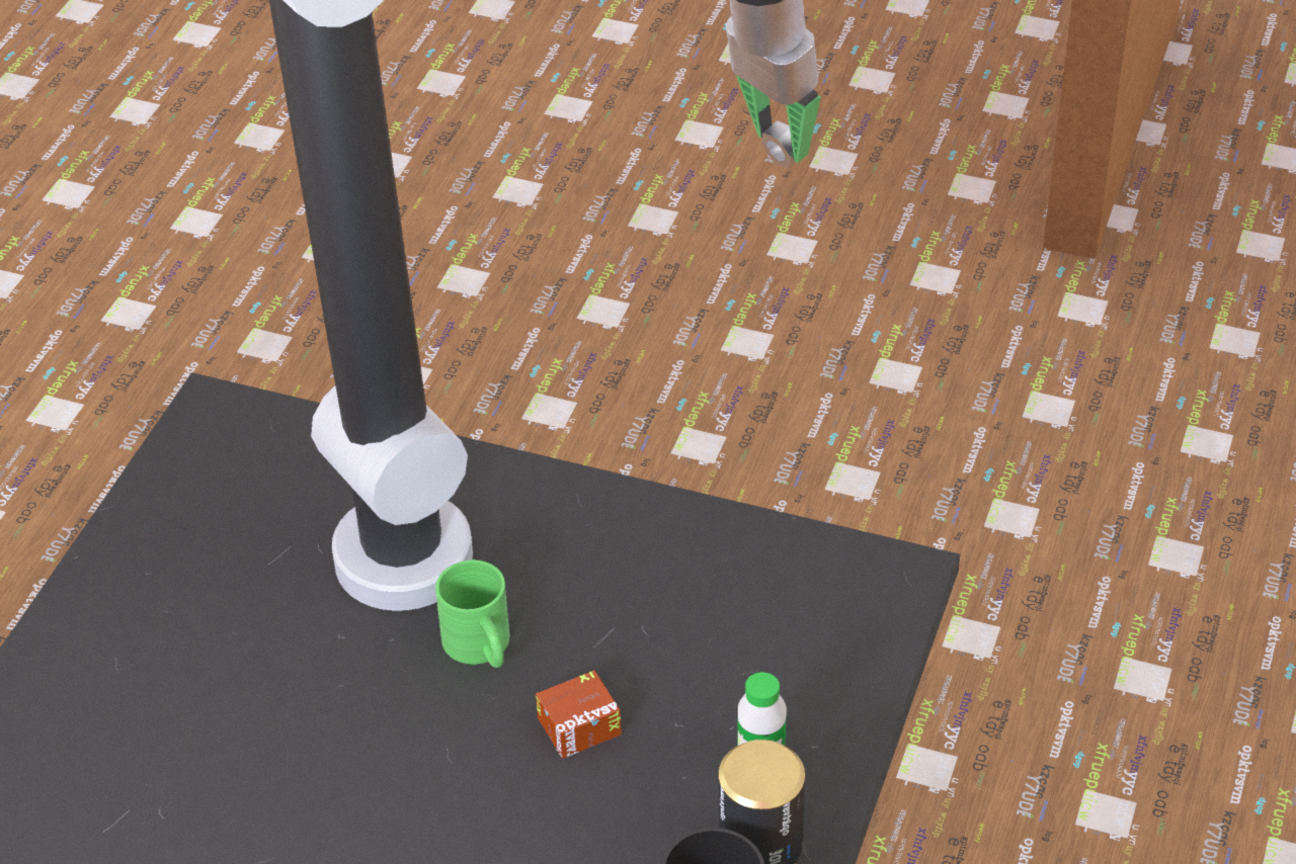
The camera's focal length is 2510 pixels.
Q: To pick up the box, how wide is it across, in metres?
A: 0.07 m
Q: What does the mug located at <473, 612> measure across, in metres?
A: 0.06 m
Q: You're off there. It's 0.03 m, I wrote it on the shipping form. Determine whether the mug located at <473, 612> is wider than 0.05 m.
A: no
